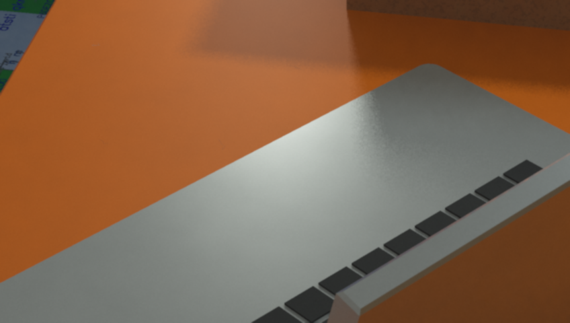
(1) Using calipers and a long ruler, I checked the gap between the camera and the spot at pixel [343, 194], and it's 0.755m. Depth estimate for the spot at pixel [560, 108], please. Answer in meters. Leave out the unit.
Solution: 0.833
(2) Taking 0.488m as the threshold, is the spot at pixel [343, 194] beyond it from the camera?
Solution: yes
